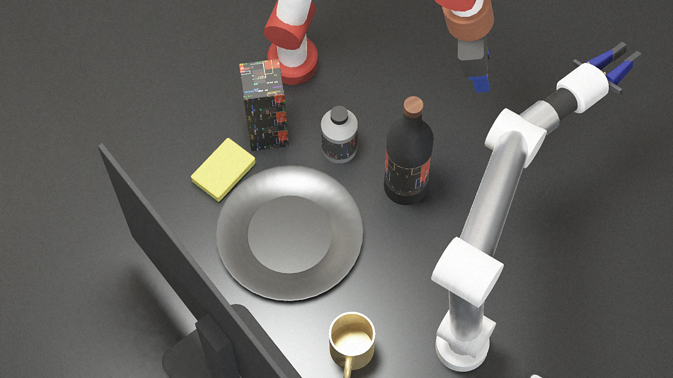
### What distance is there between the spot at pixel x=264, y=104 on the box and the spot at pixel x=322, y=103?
~0.7 feet

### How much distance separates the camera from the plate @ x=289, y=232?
Approximately 7.5 feet.

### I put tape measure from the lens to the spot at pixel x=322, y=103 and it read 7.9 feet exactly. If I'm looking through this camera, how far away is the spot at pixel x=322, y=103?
That's 7.9 feet.

